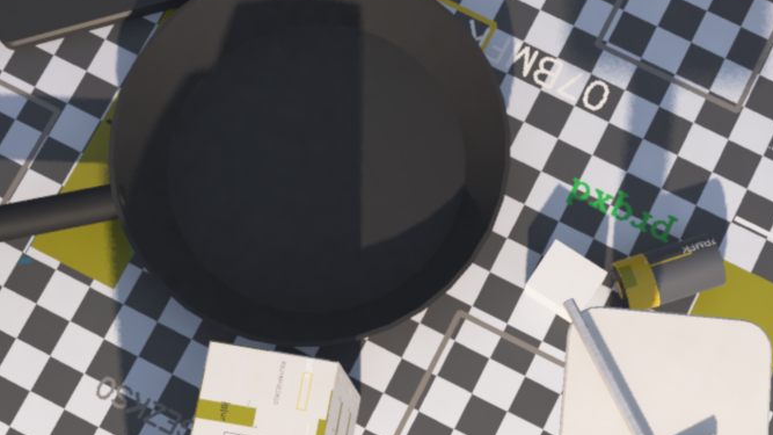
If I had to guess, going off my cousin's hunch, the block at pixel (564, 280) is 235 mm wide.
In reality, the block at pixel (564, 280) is 36 mm wide.
